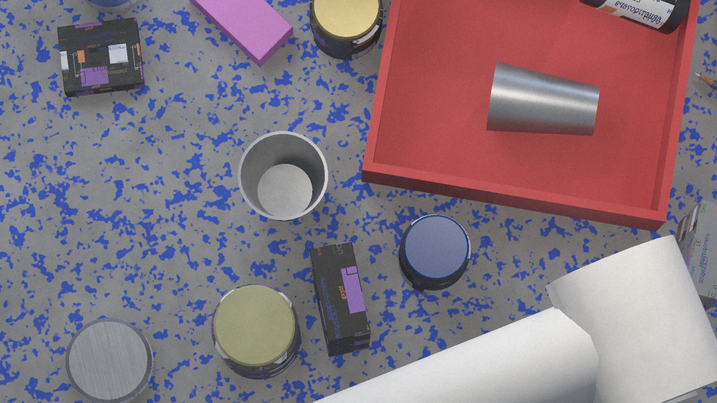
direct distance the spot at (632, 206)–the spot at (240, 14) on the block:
0.4 m
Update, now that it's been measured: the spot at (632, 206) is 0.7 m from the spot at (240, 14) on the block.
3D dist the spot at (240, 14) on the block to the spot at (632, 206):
0.7 m
